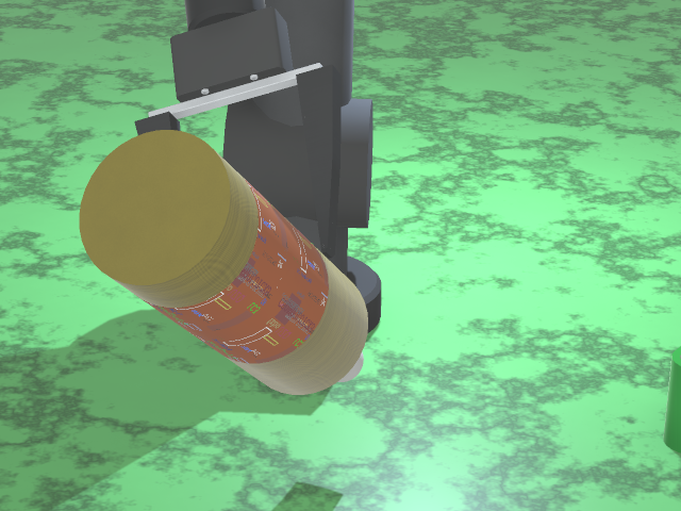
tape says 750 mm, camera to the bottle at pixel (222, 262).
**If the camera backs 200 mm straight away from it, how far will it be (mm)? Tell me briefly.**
Going by the figure you gave, it's 950 mm.

